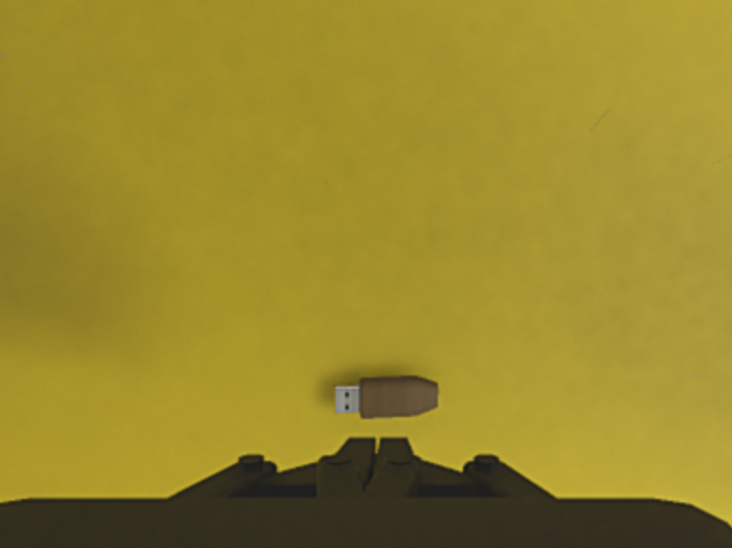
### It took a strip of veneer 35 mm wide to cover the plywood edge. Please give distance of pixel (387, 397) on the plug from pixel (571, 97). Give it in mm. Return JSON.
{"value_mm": 95}

